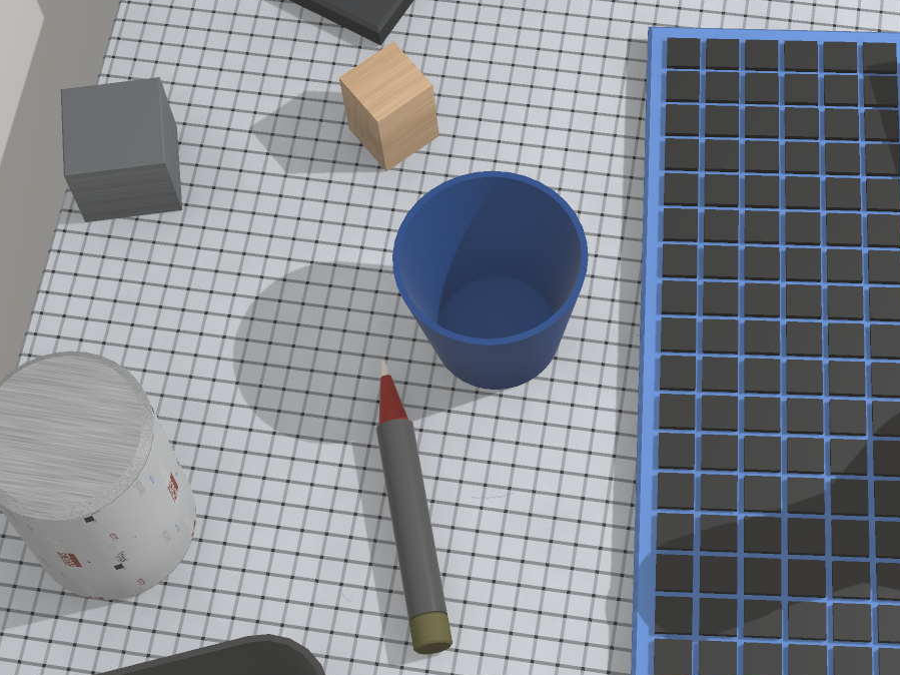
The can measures 72 millimetres across.
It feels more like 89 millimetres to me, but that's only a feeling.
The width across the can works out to 72 millimetres.
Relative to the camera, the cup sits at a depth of 972 millimetres.
